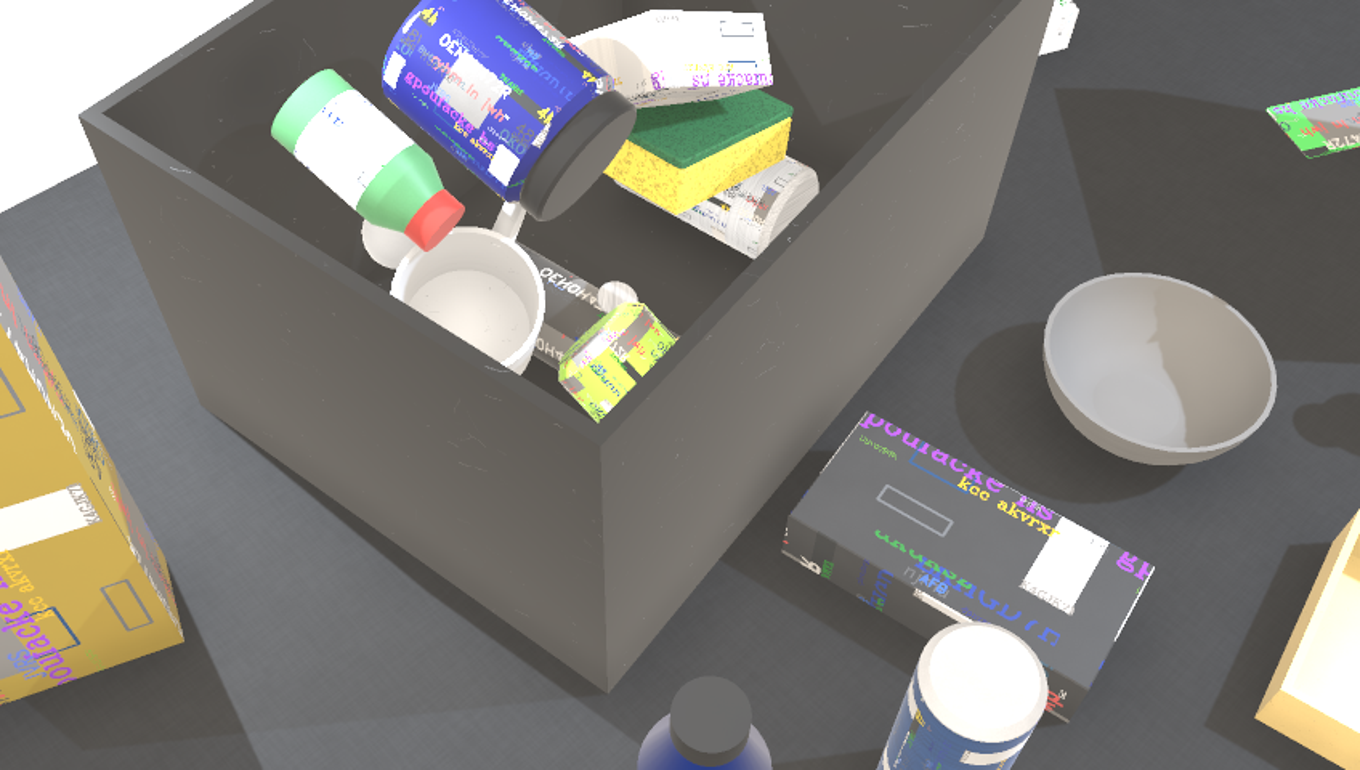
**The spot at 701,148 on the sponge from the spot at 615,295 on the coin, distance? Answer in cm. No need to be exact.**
10 centimeters

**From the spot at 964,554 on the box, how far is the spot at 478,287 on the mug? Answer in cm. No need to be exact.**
30 centimeters

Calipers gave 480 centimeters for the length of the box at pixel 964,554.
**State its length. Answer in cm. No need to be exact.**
I think there's been a mix-up: it looks like 17 centimeters, not 480 centimeters.

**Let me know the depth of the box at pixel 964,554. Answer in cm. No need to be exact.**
69 centimeters

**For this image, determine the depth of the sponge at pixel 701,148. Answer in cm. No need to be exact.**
74 centimeters

